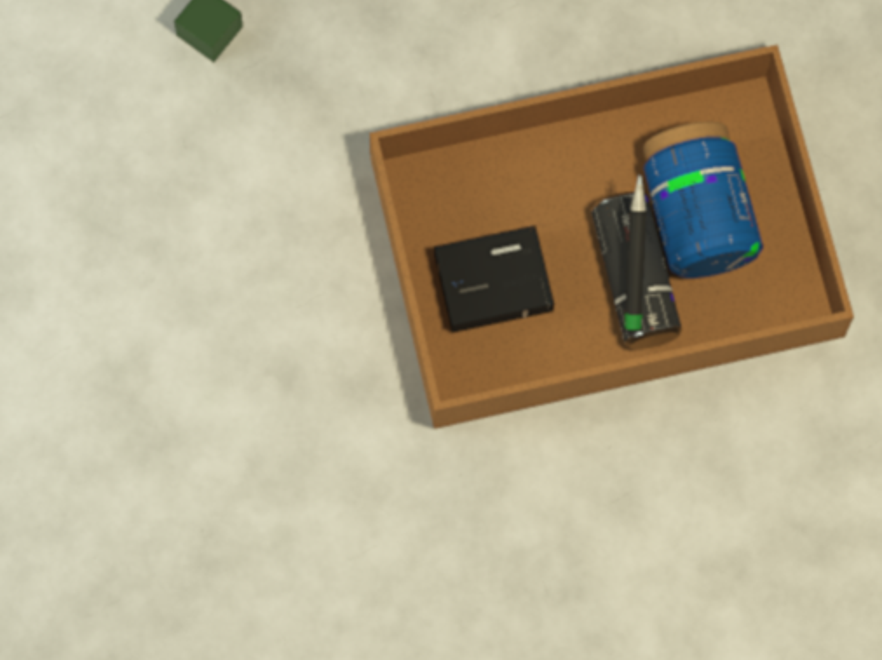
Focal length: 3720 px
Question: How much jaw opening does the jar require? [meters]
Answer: 0.08 m

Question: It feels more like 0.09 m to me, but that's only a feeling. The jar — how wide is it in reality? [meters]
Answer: 0.08 m

